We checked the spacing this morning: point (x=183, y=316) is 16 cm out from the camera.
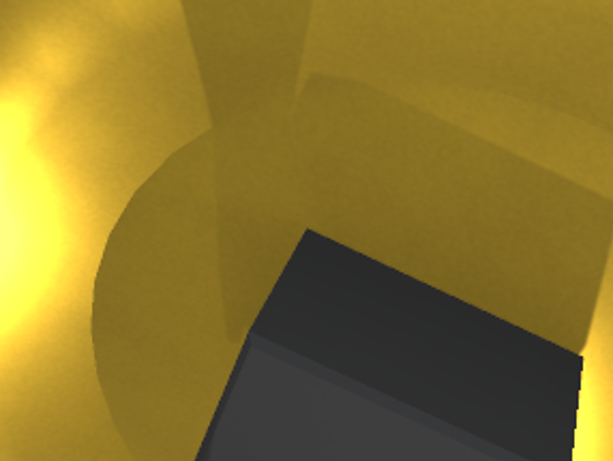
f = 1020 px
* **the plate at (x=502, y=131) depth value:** 12.7 cm.
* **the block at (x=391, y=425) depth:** 12.5 cm.
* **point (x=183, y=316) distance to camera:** 16 cm.
